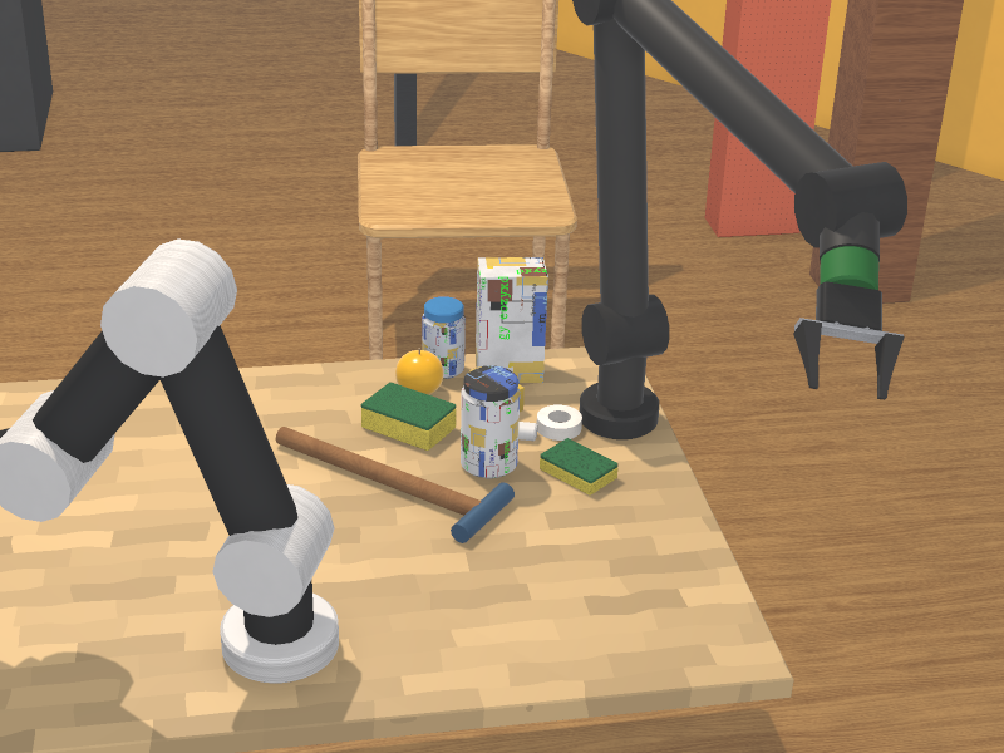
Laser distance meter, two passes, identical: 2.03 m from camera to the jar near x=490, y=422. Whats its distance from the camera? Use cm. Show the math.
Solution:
Distance from the camera = 203.0 cm (your figure)
No estimate is needed, so the answer is 203.0 cm.
